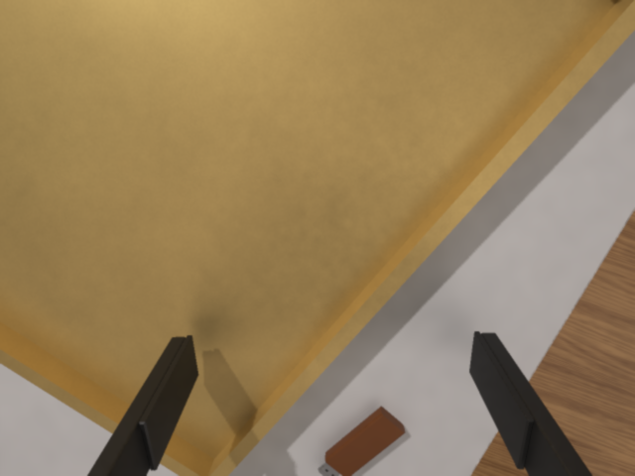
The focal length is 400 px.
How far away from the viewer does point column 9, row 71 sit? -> Roughly 0.133 metres.
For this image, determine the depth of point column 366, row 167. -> Roughly 0.135 metres.
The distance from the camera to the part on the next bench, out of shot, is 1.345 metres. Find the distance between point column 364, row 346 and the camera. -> Roughly 0.157 metres.
